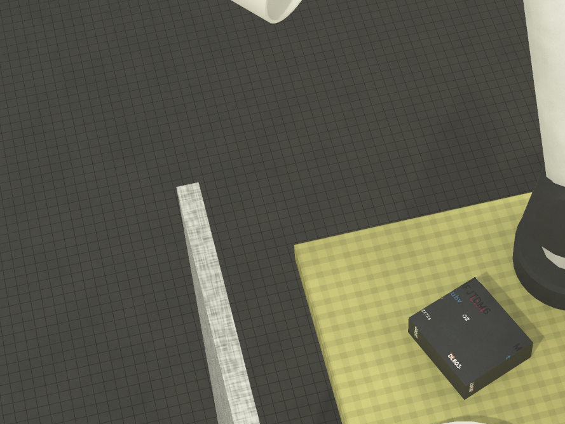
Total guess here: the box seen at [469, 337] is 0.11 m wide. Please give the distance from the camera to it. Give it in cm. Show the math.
Actual span ≈ 8.1 cm
Edges: (436, 365), (503, 309)
Apparent span = √((503 - 436)² + (365 - 309)²) = 87 px
Focal length ≈ 1600 px
Depth = focal length × actual span / apparent span = 1600 × 8.1 / 87 = 149.0 cm
